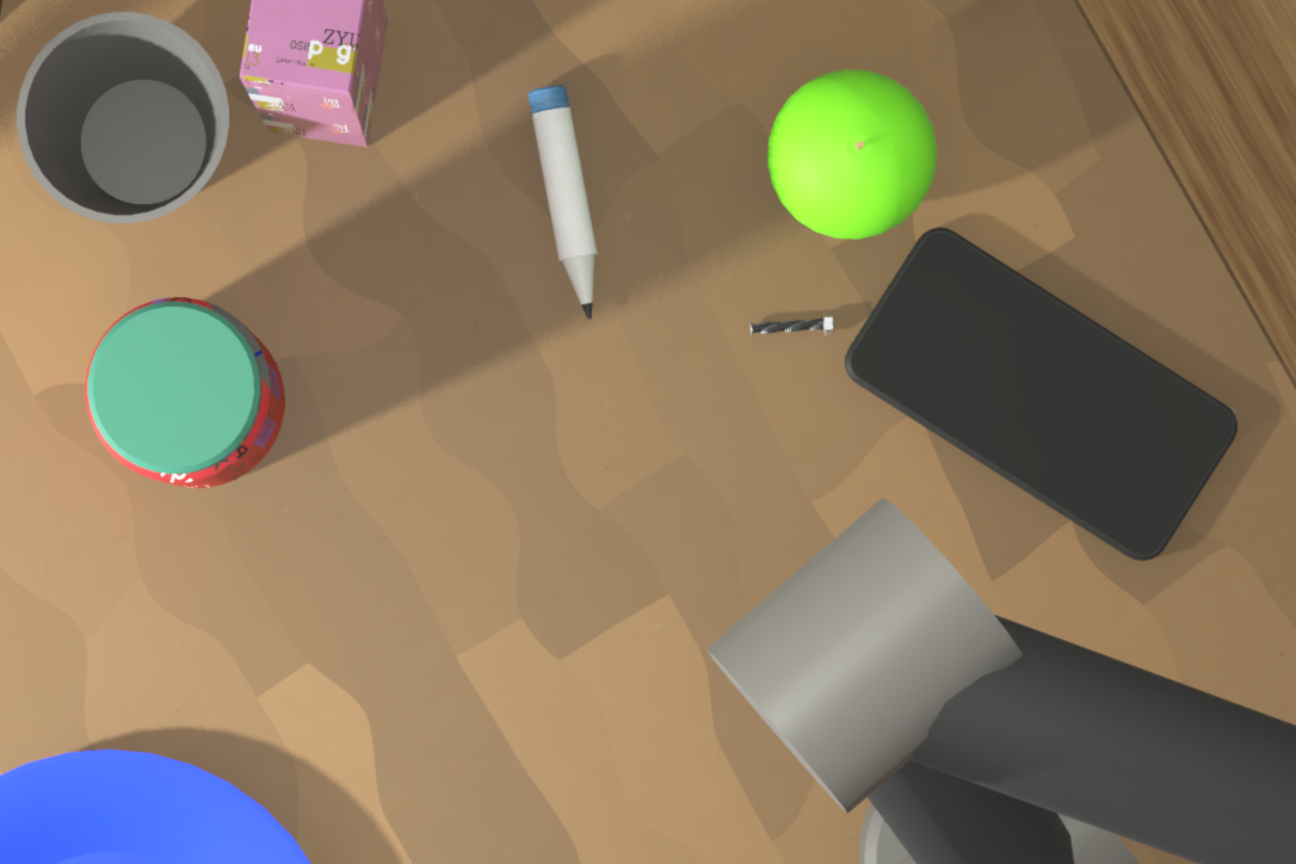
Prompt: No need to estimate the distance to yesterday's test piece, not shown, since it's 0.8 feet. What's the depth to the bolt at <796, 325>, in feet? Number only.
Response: 5.4

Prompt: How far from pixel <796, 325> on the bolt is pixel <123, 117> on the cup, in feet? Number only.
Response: 0.9

